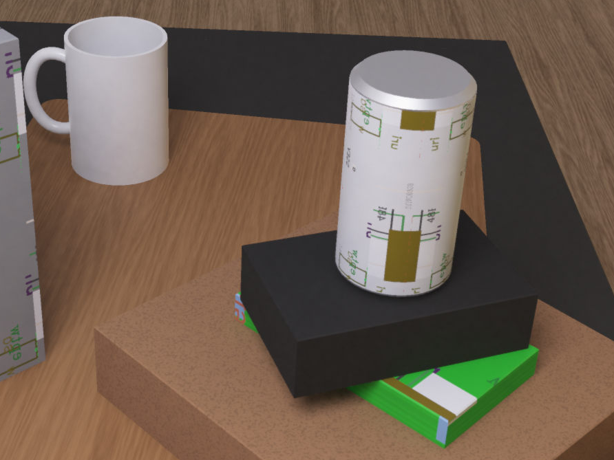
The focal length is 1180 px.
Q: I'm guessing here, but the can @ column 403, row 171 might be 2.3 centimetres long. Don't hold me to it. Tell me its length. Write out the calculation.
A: Depth ~ 63.4 cm
Edges: (395, 298), (415, 51)
Size in the image = sqrt((415 - 395)**2 + (298 - 51)**2) = 248 px
Actual size = depth * size in the image / focal length = 63.4 * 248 / 1180 = 13.3 cm
